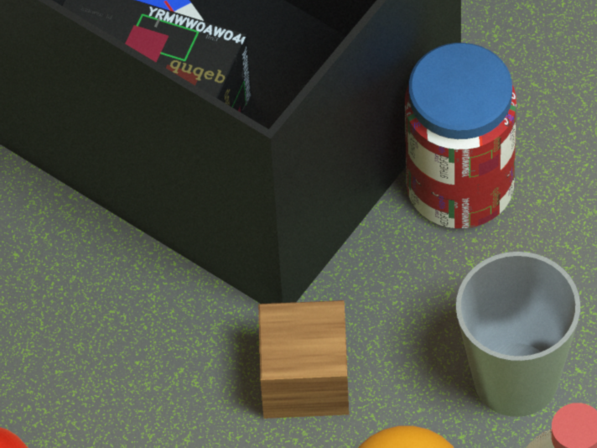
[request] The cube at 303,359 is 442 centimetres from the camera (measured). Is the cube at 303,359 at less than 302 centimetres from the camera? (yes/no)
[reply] No.
